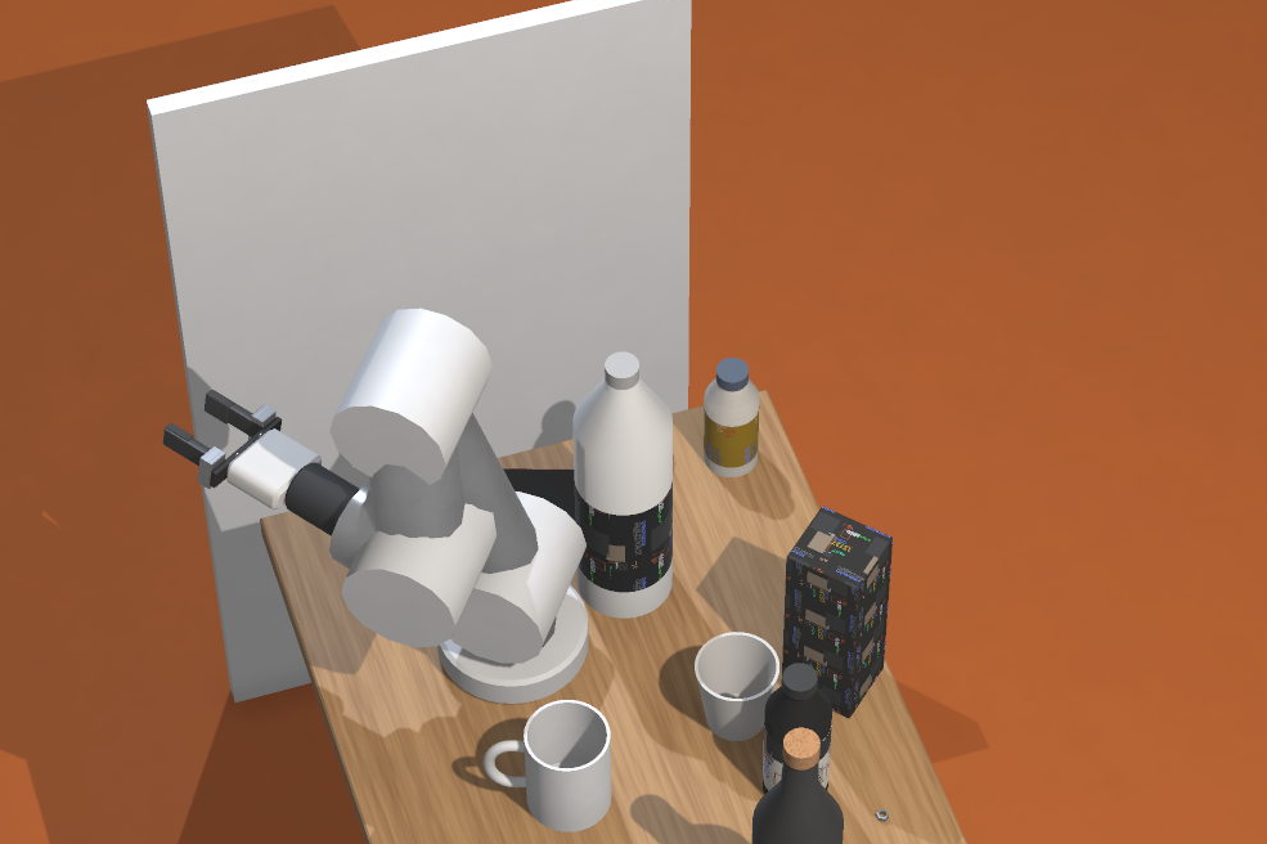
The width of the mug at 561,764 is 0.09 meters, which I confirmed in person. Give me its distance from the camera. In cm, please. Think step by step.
Actual size = 9.0 cm (your figure)
Opposite edges: (526, 798), (609, 733)
Size in pixels = √((609 - 526)² + (798 - 733)²) = 105 px
Focal length ≈ 4190 px
Distance from the camera = focal length × actual size / size in pixels = 4190 × 9.0 / 105 = 359.1 cm
